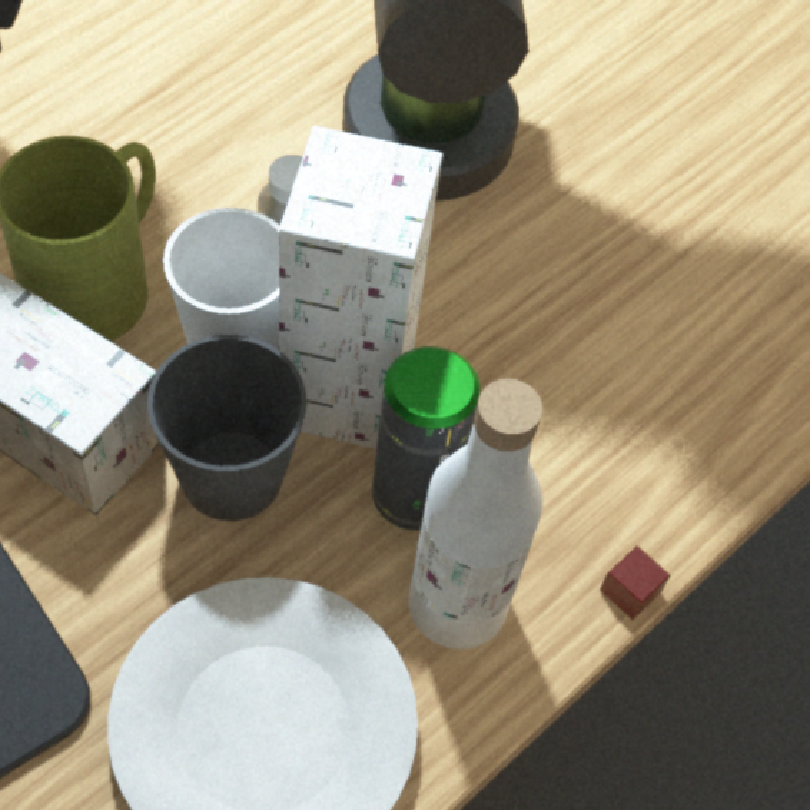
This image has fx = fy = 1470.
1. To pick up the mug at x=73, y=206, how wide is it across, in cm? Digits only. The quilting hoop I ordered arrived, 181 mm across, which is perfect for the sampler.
8.4
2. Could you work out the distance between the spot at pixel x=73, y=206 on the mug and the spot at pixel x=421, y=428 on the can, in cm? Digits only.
31.3
